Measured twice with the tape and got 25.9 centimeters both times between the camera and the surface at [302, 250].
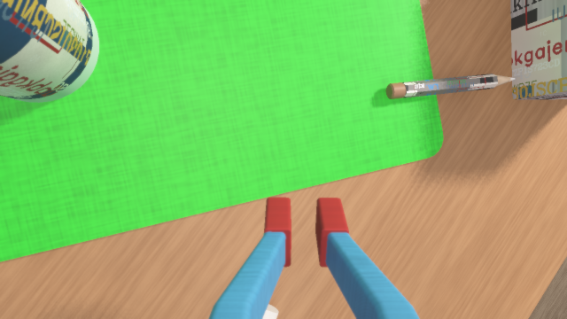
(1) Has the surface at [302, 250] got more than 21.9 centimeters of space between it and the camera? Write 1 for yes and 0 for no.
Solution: 1
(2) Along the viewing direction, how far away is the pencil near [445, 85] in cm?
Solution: 26.6 centimeters
